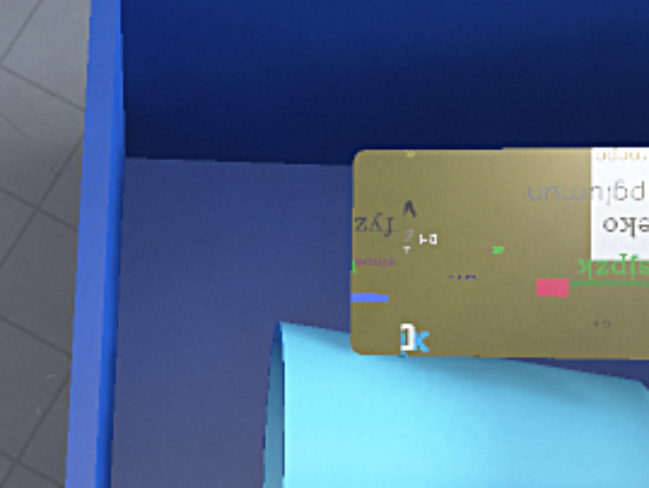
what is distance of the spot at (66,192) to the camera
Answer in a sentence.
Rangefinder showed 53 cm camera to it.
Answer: That's 53 cm.
